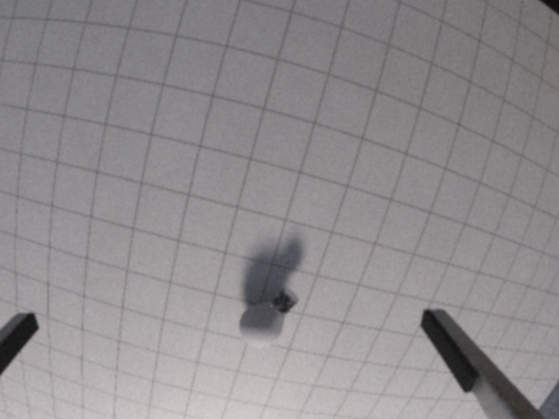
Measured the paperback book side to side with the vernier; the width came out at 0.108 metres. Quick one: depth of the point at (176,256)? 0.239 metres
